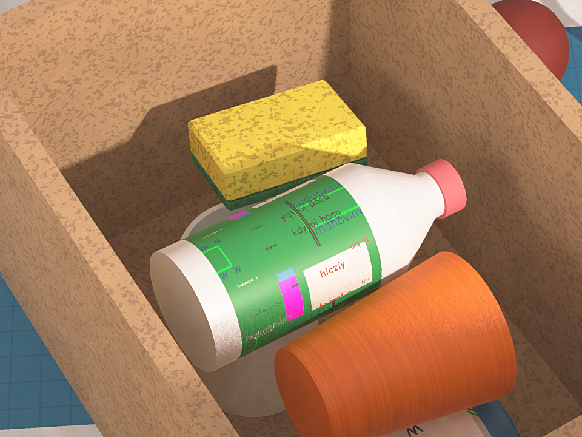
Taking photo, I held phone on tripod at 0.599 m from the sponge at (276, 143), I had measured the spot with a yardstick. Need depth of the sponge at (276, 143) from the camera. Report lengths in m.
0.599
